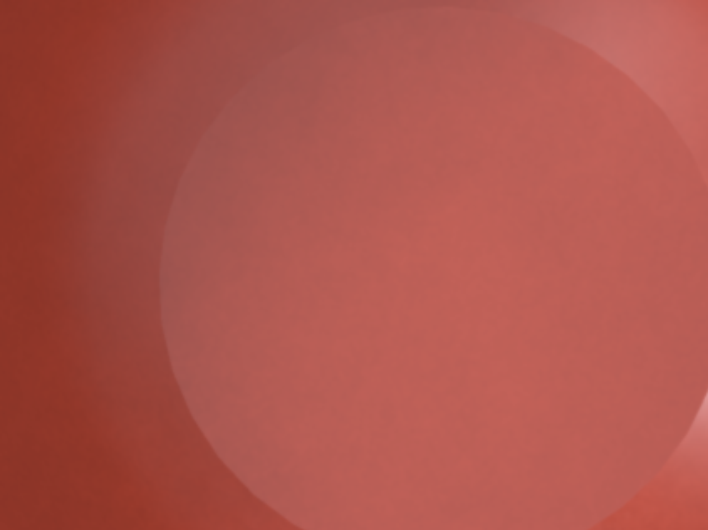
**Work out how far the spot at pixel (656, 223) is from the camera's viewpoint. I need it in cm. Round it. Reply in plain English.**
About 40 centimeters.

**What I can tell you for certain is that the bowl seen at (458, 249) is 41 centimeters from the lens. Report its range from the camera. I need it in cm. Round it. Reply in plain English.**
That's 41 centimeters.

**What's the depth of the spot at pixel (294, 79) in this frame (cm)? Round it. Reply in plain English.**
The camera is 41 centimeters from the spot at pixel (294, 79).

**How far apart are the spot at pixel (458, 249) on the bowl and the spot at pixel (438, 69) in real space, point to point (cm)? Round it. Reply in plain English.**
I get 2 centimeters.

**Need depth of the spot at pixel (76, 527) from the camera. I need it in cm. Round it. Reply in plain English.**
The depth is 39 centimeters.

